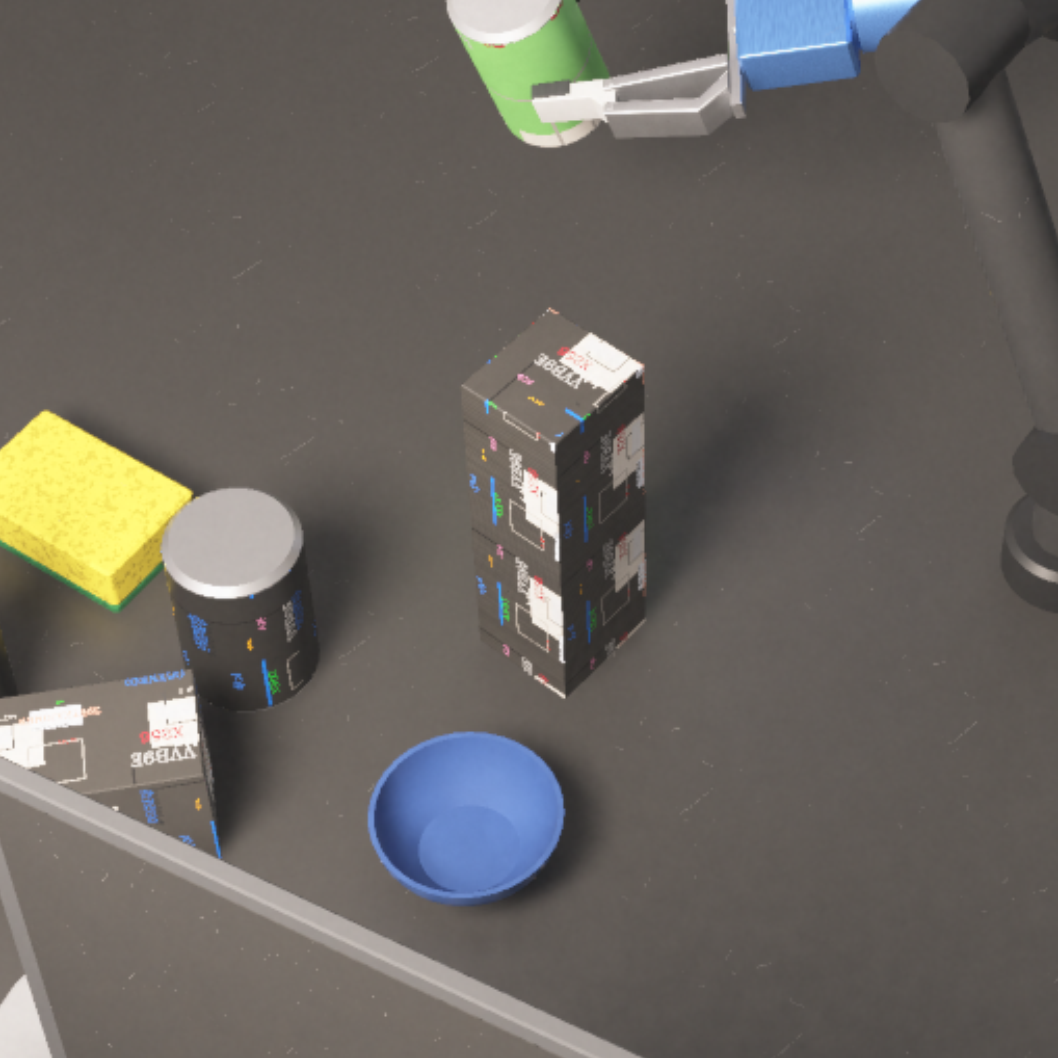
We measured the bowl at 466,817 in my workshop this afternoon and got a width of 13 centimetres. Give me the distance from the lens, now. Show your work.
Actual size: about 13.0 cm (your figure)
Edge pixels: (368, 818), (562, 818)
Size in the image = 562 - 368 = 194 px
Focal length: about 2920 px
Depth = focal length * actual size / size in the image = 2920 * 13.0 / 194 = 195.7 cm
